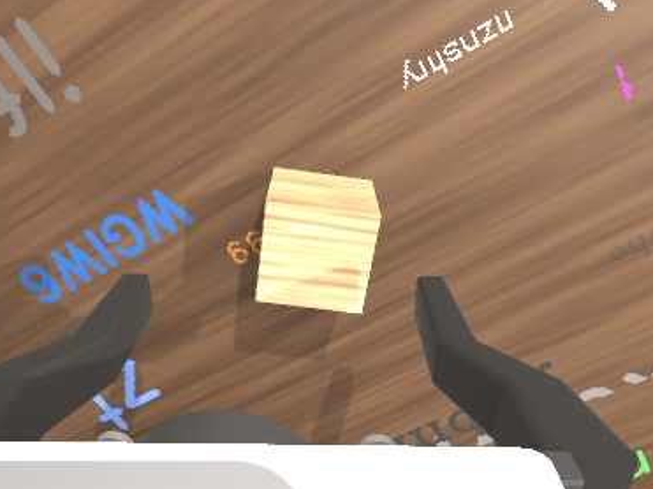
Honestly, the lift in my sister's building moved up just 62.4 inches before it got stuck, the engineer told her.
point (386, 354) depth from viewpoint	7.9 inches.
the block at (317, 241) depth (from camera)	5.8 inches.
